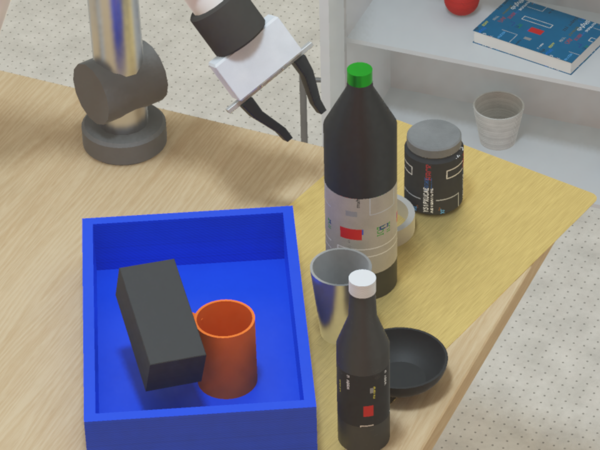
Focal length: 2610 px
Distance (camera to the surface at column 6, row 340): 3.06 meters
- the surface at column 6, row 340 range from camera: 3.06 meters
